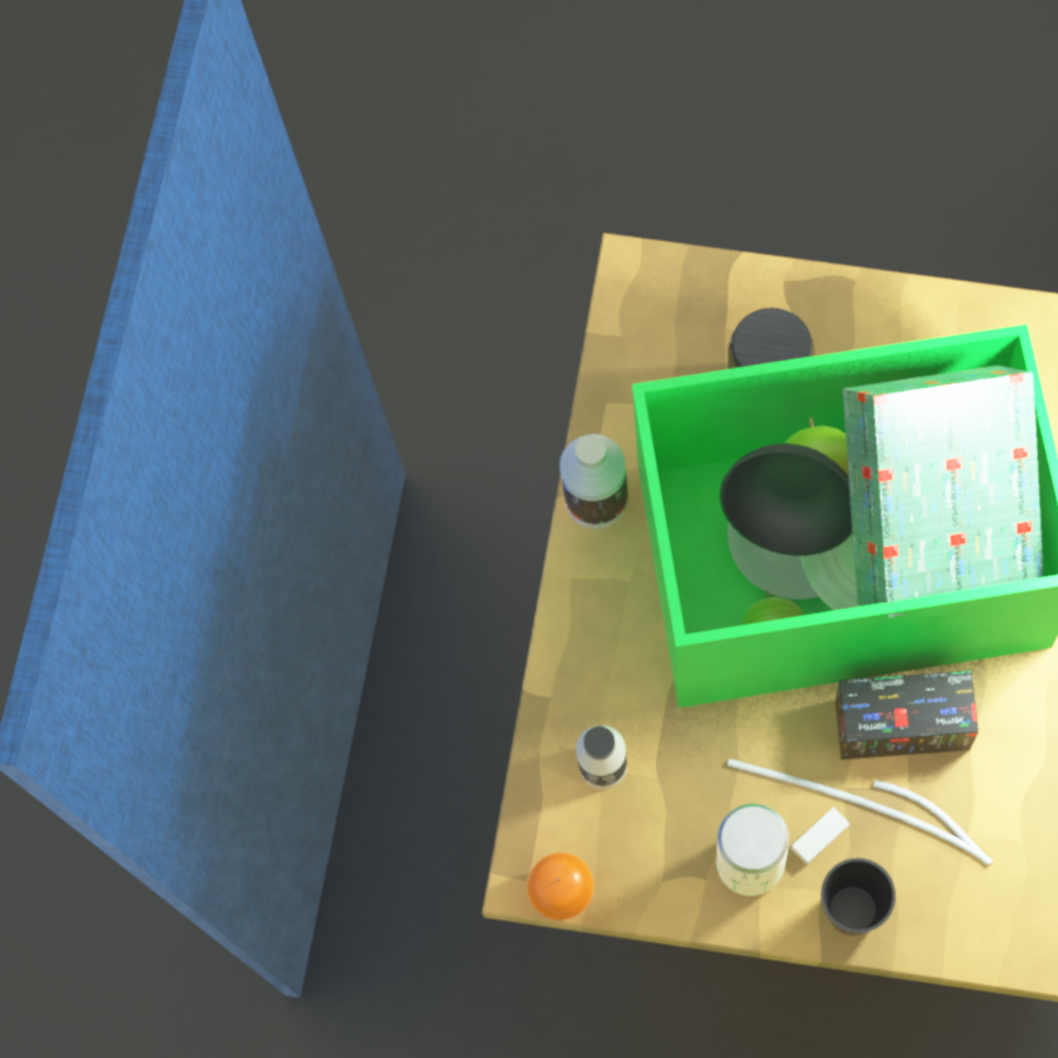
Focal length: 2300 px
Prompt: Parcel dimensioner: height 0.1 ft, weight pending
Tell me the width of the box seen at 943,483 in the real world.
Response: 0.6 ft

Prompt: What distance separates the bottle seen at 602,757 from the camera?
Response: 7.1 ft

